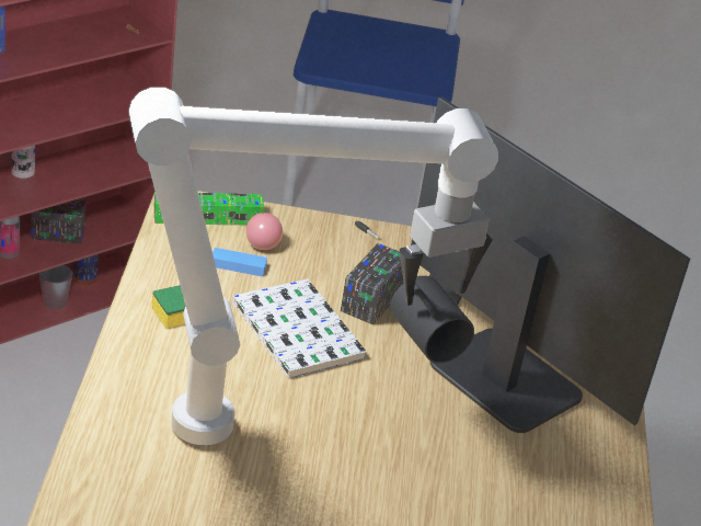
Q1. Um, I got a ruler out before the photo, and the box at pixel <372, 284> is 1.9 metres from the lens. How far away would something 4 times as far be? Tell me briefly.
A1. That would be 7.6 metres.

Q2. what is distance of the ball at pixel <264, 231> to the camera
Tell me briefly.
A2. That's 1.99 metres.

